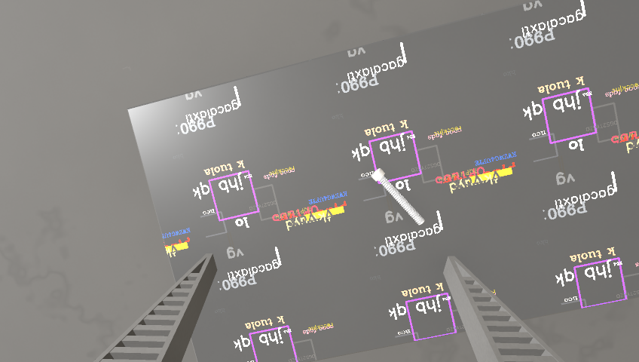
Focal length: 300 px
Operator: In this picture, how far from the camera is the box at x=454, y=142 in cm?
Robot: Approximately 11.3 cm.
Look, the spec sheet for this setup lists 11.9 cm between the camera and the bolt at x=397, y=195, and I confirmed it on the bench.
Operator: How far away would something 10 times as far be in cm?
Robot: 119 cm.
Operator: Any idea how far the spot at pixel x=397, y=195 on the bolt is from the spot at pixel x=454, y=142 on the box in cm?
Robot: Approximately 3.1 cm.
